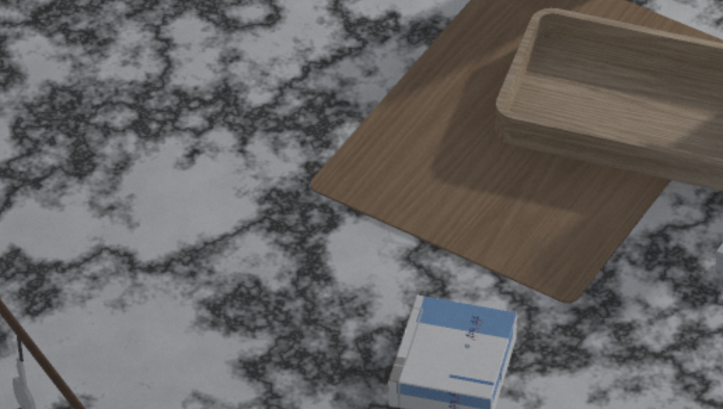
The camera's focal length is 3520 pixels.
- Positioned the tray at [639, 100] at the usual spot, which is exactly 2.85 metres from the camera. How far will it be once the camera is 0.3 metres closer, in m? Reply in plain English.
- It works out to 2.55 metres.
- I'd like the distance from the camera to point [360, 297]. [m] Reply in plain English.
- 2.71 metres.
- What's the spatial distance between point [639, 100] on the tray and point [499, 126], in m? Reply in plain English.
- Straight line: 0.12 metres.
